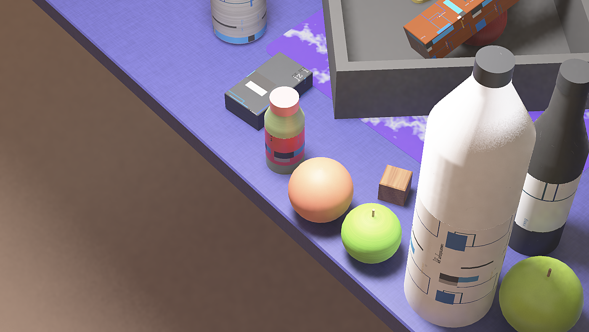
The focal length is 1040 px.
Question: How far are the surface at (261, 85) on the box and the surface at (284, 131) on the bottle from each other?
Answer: Approximately 119mm.

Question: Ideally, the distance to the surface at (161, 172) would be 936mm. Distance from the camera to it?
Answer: 2171mm.

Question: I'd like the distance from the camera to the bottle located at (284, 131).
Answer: Approximately 1062mm.

